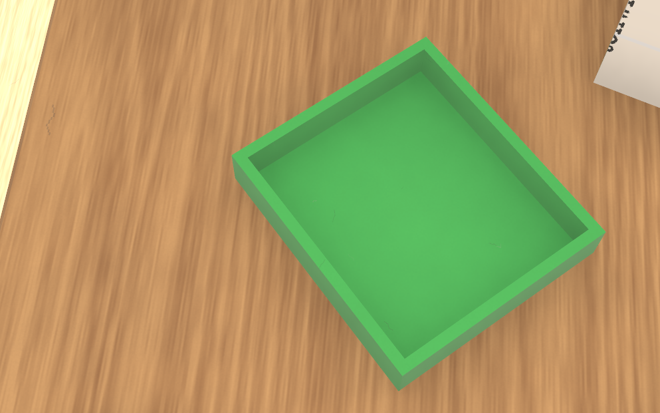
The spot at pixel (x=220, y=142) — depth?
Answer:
Roughly 15.6 inches.
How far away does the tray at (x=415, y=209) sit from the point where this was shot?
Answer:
Around 14.9 inches.
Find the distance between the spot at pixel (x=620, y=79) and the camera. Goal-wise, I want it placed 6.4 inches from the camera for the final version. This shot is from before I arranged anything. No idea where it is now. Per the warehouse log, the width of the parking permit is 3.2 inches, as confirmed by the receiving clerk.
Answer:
Somewhere near 15.7 inches.
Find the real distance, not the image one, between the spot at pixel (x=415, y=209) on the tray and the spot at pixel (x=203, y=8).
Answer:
About 5 inches, straight-line.
